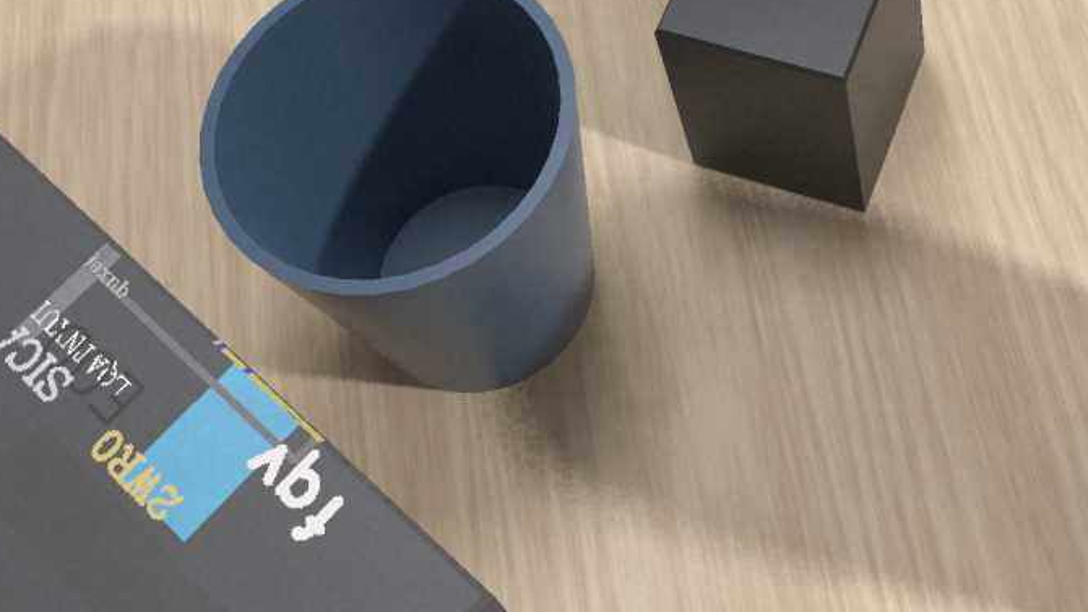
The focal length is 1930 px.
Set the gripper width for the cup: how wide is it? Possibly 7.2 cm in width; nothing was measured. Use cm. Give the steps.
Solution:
Depth: about 40.6 cm
Endpoints: (253, 28), (595, 275)
Apparent span = sqrt((595 - 253)^2 + (275 - 28)^2) = 422 px
Real span = depth * apparent span / focal length = 40.6 * 422 / 1930 = 8.9 cm
